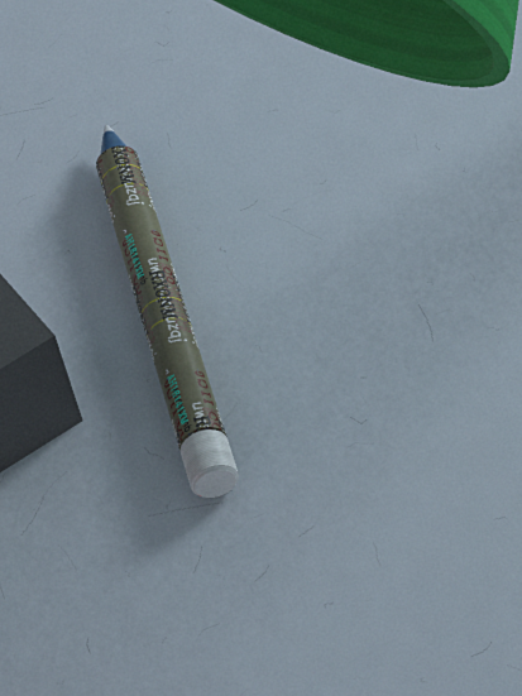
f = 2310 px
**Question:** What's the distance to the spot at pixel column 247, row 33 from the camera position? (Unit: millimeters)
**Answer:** Maybe 718 mm.

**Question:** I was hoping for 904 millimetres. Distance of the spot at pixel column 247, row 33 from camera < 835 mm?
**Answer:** yes

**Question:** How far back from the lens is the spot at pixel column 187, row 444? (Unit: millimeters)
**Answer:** Looks like 604 mm.

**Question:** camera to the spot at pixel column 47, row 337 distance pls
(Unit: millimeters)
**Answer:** It's about 601 mm away.

